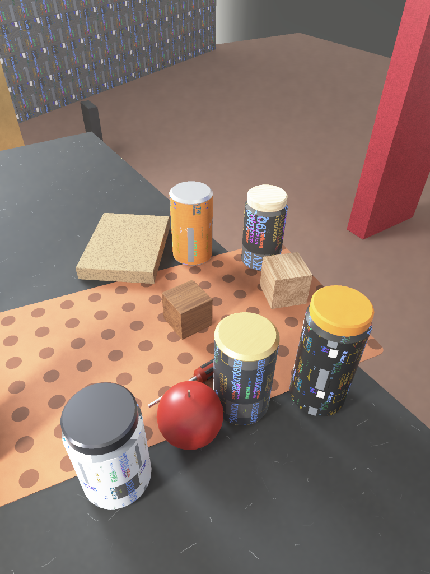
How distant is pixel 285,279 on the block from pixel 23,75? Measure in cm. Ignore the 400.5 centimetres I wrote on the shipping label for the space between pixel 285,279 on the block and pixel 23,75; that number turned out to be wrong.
roughly 332 centimetres
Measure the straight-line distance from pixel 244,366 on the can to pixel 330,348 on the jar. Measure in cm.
roughly 8.5 centimetres
